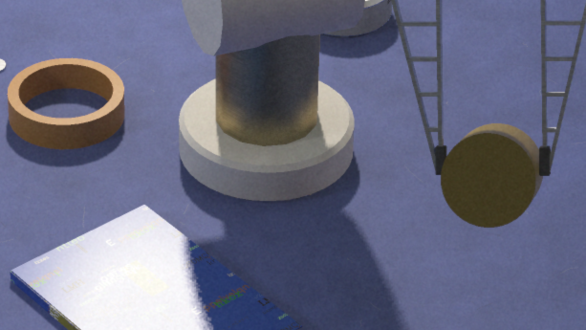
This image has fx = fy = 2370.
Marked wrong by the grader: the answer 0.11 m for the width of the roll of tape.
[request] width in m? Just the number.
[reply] 0.09
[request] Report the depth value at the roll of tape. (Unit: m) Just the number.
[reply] 1.86
